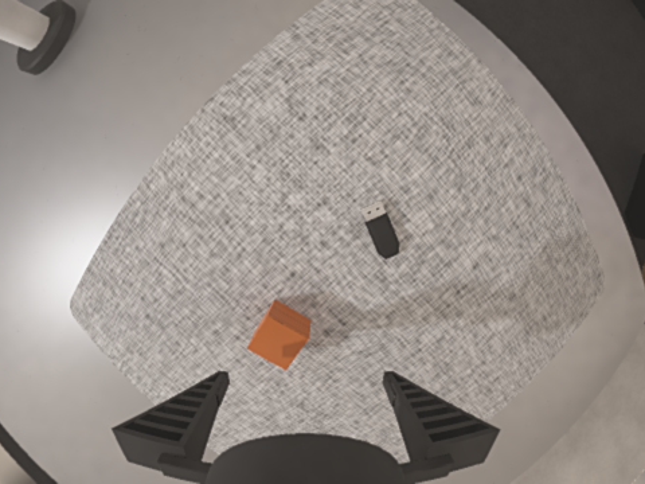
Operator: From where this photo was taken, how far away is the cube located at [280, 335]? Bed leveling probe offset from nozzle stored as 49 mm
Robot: 170 mm
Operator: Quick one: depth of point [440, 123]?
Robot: 180 mm
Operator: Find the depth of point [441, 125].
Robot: 180 mm
